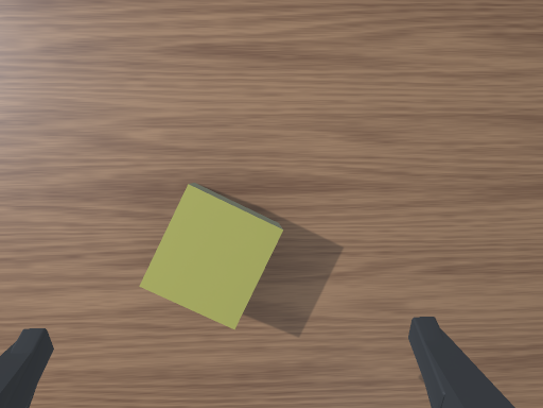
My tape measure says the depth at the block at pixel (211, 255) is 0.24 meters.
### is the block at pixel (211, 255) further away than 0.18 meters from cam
yes

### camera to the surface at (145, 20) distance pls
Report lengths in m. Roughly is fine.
approx. 0.26 meters

